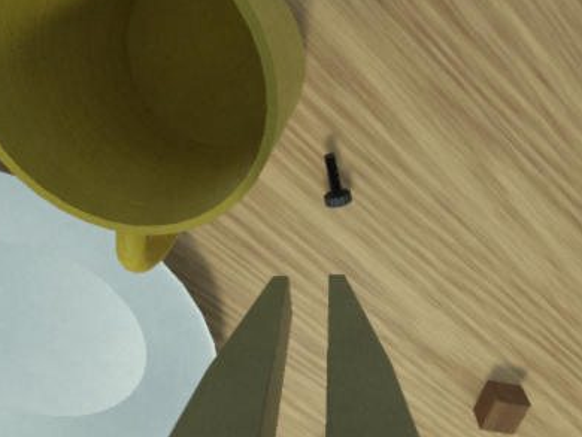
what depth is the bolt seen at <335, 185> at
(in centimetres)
22.3
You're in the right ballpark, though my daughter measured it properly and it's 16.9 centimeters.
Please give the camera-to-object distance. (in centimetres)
16.9
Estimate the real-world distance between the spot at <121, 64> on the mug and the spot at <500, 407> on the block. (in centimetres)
21.8
